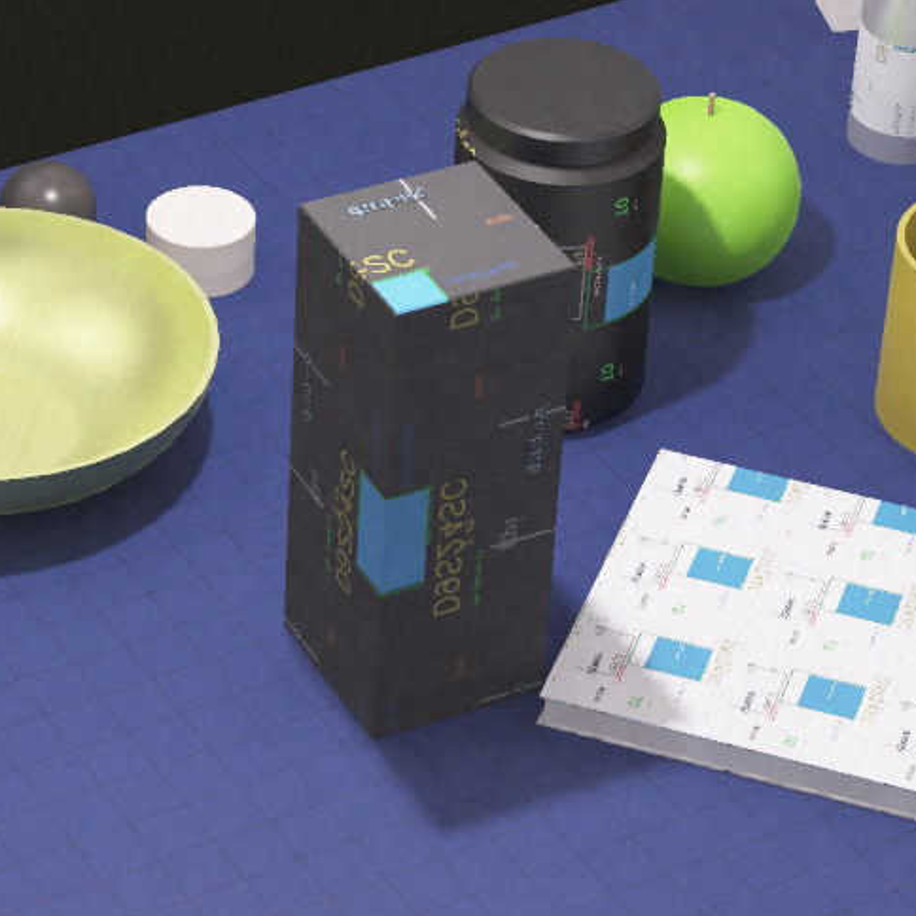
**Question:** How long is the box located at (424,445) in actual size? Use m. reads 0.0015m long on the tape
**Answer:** I think there's been a mix-up: it looks like 0.21m, not 0.0015m.

